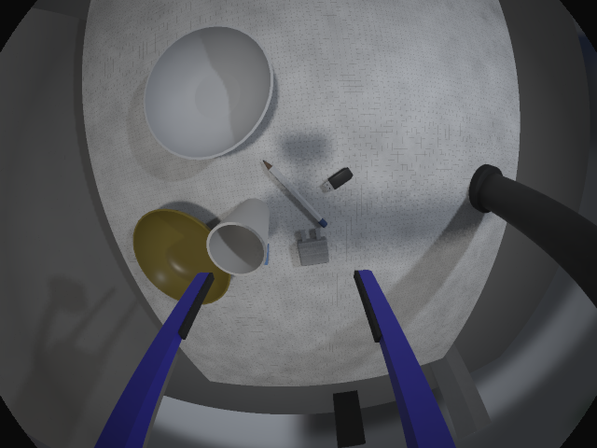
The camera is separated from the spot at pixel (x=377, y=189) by 30 centimeters.
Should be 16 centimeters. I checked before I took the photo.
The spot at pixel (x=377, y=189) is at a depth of 16 centimeters.
